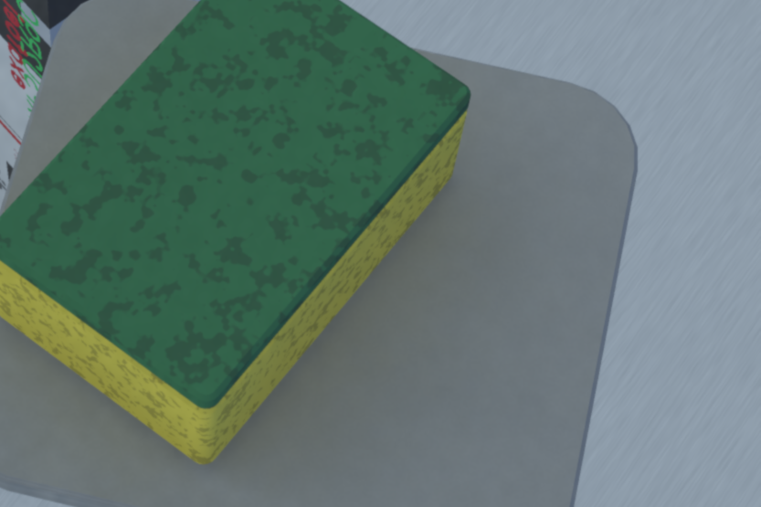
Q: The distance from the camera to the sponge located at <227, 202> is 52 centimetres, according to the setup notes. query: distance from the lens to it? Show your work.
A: Distance from the camera: about 52.0 cm (your figure)
Answer: 52.0 cm
